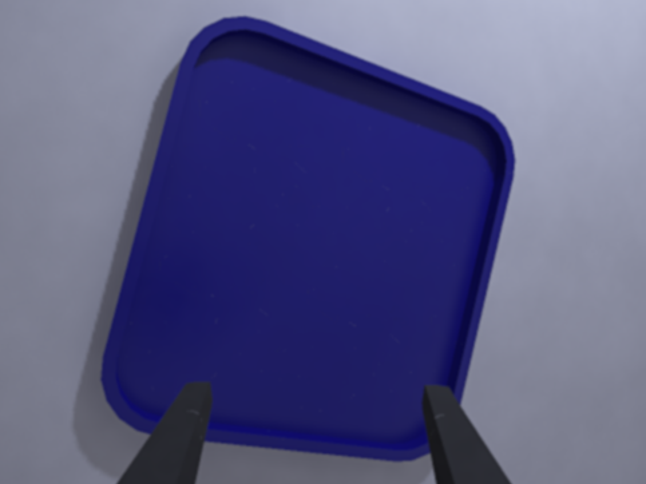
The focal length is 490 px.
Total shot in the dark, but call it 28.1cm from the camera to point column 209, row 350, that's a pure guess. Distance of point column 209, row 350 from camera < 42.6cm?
Yes
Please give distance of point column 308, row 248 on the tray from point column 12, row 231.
16.8cm
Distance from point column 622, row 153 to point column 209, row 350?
36.1cm
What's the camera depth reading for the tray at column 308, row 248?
31.8cm
